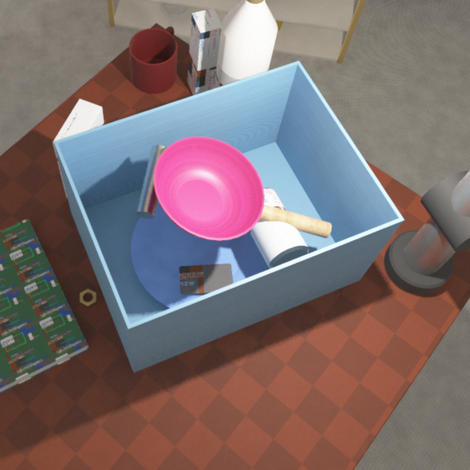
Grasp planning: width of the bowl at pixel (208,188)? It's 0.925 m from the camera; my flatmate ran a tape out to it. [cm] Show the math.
Distance = 92.5 cm (from the question)
Endpoints: (157, 163), (260, 215)
Apparent span = √((260 - 157)² + (215 - 163)²) = 115 px
Focal length ≈ 650 px
True span = distance × apparent span / focal length = 92.5 × 115 / 650 = 16.4 cm
